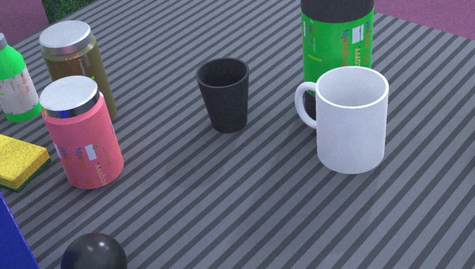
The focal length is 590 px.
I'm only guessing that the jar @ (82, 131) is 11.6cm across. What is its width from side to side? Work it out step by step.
Depth ≈ 70.4 cm
Edge pixels: (52, 142), (111, 122)
Span in pixels = sqrt((111 - 52)^2 + (142 - 122)^2) = 62 px
Real span = depth * span in pixels / focal length = 70.4 * 62 / 590 = 7.4 cm
